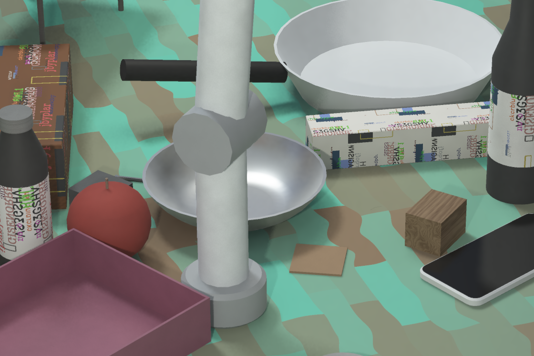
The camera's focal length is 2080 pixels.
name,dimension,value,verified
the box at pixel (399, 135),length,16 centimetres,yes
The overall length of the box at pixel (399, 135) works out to 16 centimetres.
